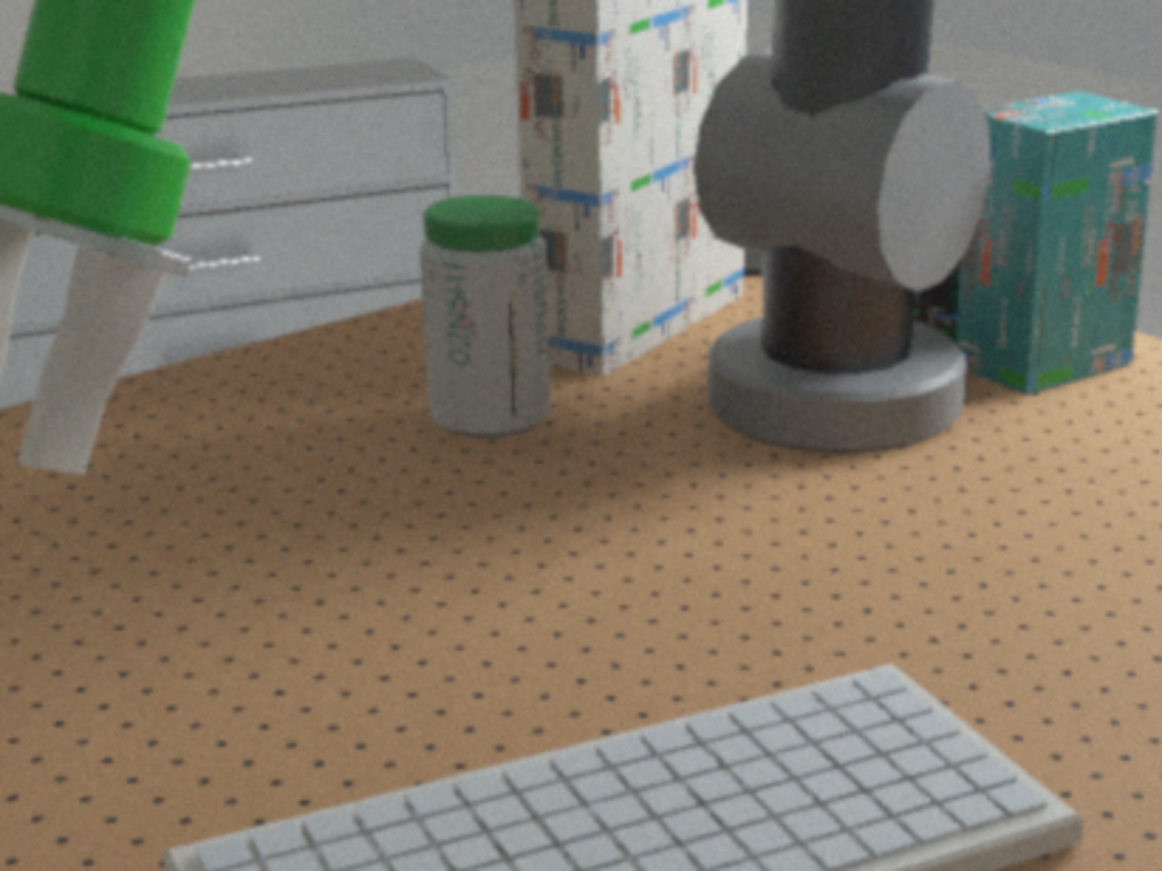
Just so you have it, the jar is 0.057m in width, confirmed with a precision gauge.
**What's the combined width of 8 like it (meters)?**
0.456m

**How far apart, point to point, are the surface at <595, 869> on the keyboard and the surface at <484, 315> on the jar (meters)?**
0.386m

